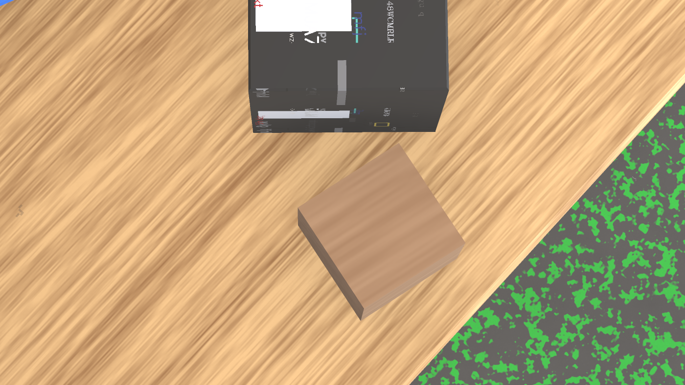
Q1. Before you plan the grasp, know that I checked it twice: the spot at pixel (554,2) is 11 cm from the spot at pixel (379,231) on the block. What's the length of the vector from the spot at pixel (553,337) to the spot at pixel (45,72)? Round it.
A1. 63 cm.

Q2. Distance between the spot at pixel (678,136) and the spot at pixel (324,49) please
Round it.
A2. 69 cm.

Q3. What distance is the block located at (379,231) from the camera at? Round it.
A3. 67 cm.

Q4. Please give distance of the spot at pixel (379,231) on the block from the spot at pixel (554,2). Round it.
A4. 11 cm.

